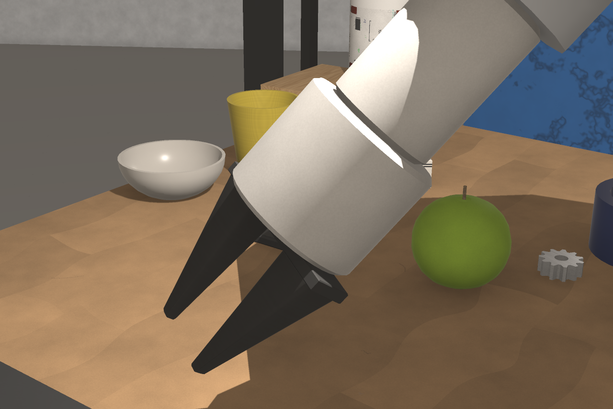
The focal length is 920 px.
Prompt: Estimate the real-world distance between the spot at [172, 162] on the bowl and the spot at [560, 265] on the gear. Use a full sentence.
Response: Taking depth into account, the spot at [172, 162] on the bowl and the spot at [560, 265] on the gear are 39.1 cm apart.

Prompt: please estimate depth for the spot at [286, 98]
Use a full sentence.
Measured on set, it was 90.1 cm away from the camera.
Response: The z-distance from the camera to the spot at [286, 98] is 90.1 cm.

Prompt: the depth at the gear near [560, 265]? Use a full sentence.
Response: The distance between the lens and the gear near [560, 265] is 69.3 cm.

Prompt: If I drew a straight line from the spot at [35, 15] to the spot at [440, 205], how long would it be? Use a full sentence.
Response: A string stretched from the spot at [35, 15] to the spot at [440, 205] would measure 411.2 cm.

